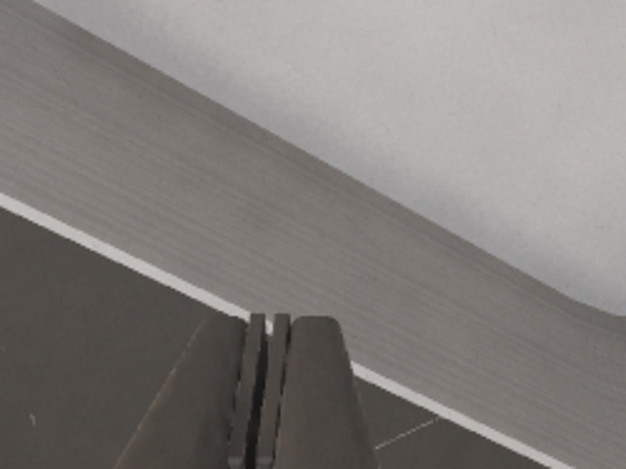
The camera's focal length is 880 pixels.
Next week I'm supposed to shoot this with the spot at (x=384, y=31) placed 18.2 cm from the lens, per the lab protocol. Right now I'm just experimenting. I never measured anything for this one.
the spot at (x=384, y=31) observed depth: 15.9 cm
